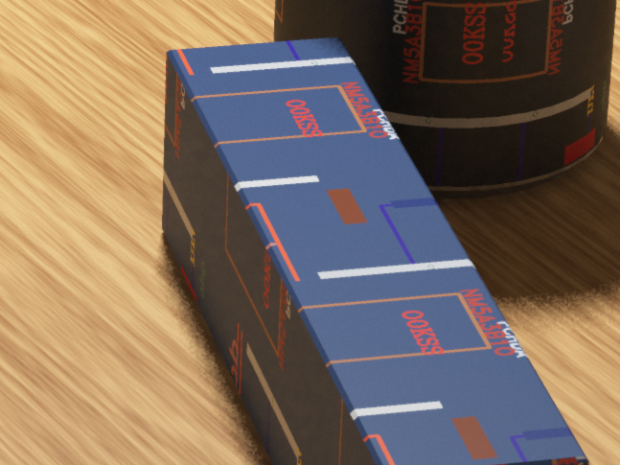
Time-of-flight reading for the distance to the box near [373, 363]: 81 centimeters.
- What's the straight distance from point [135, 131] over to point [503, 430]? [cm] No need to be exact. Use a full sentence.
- A string stretched from point [135, 131] to point [503, 430] would measure 22 centimeters.
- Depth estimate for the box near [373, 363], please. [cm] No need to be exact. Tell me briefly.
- The depth of the box near [373, 363] is 81 centimeters.
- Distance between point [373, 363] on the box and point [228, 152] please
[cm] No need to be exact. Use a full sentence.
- The 3D distance between point [373, 363] on the box and point [228, 152] comes to 9 centimeters.
